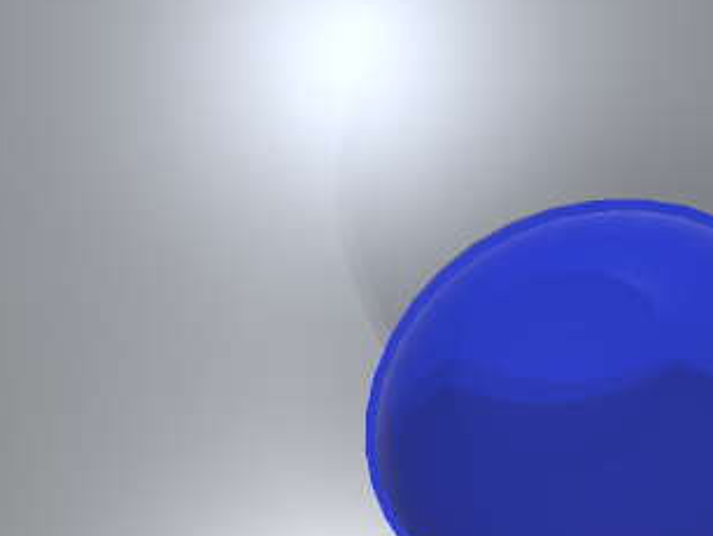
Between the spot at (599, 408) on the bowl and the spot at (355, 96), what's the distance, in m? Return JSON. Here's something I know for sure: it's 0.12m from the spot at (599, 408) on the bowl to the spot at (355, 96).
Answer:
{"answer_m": 0.12}
